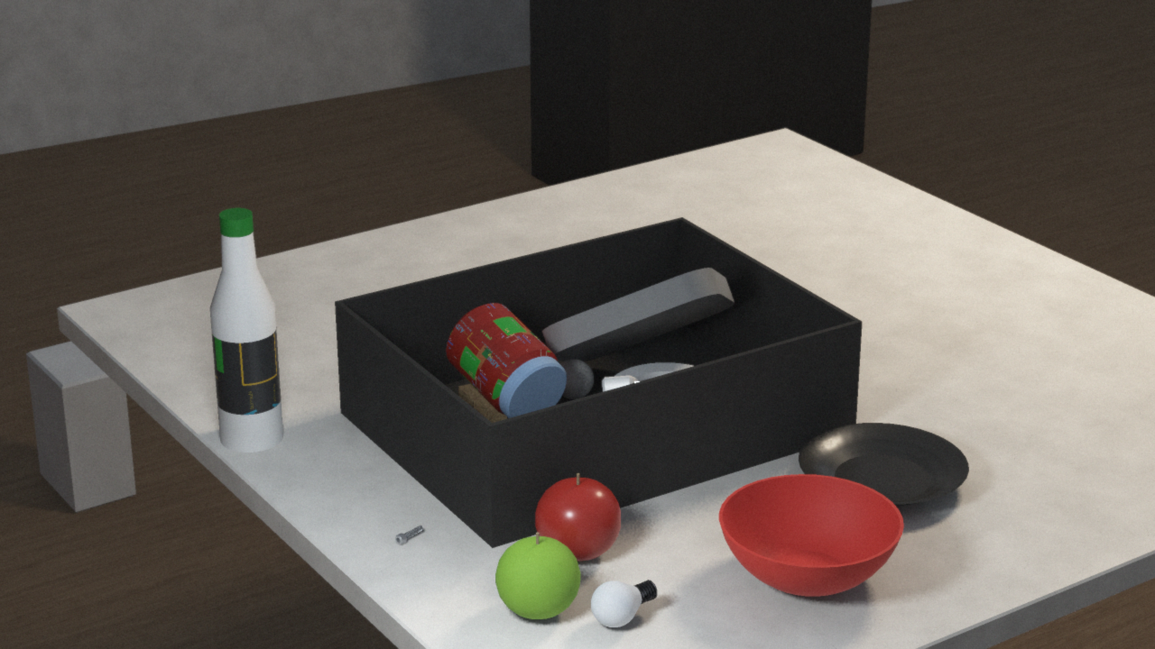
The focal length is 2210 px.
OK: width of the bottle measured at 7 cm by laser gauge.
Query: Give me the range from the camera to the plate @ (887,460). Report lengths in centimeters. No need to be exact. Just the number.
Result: 246
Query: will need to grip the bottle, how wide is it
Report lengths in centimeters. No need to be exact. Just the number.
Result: 7
